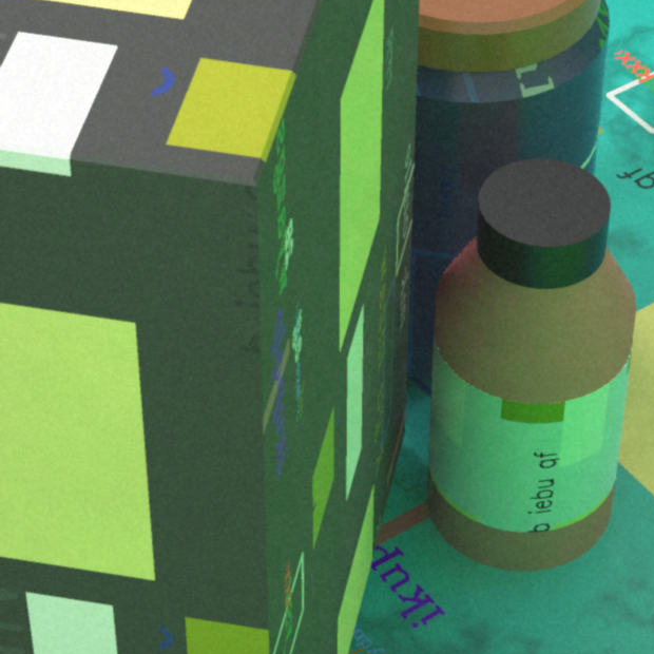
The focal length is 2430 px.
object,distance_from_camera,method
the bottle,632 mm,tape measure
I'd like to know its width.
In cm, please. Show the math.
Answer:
Distance = 63.2 cm, as given
Endpoints: (433, 359), (628, 370)
Size in the image = sqrt((628 - 433)^2 + (370 - 359)^2) = 195 px
Actual size = distance * size in the image / focal length = 63.2 * 195 / 2430 = 5.1 cm
